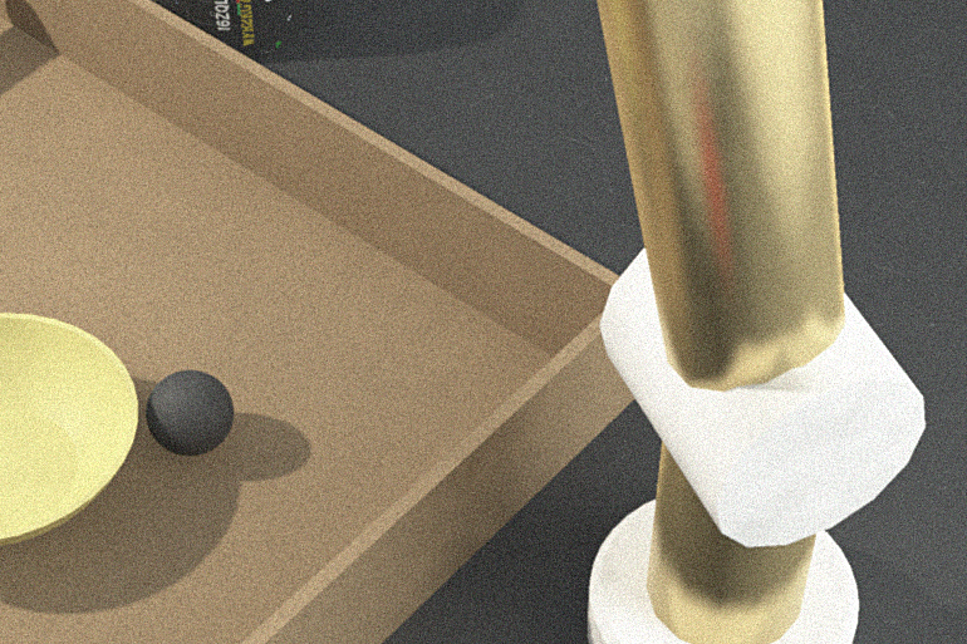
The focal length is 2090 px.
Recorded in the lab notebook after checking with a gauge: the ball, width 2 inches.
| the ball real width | 2 inches |
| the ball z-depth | 48.9 inches |
